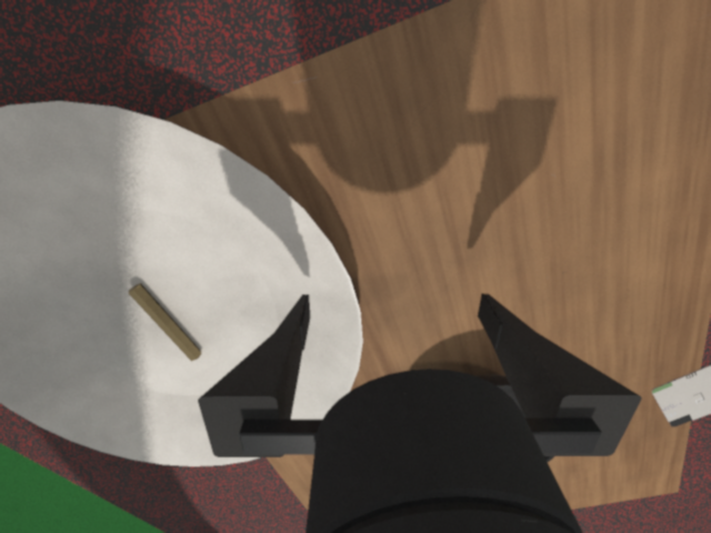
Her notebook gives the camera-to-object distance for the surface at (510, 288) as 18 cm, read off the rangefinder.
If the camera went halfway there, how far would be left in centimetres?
9 cm

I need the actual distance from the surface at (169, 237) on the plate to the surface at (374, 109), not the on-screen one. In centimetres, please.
10.8 cm

